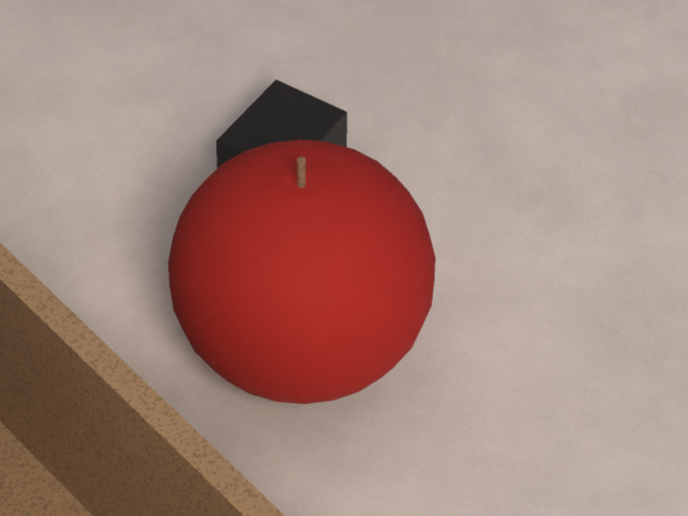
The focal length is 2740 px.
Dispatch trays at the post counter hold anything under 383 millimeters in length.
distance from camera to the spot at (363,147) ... 911 millimeters
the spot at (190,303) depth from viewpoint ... 801 millimeters
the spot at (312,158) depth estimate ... 805 millimeters
